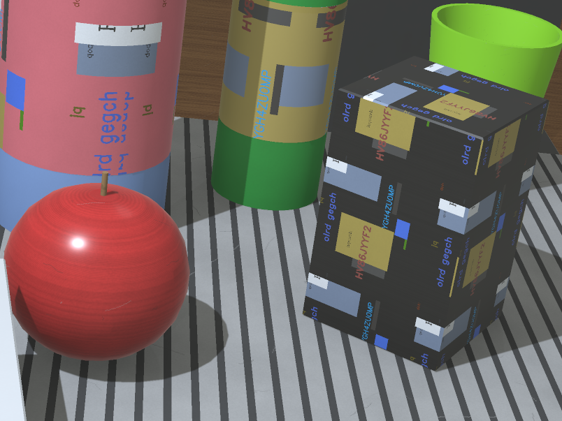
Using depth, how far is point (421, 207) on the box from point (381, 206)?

My estimate is 0.02 meters.

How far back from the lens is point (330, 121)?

Around 2.887 meters.

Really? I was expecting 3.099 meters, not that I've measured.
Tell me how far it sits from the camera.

I'd say 2.887 meters.

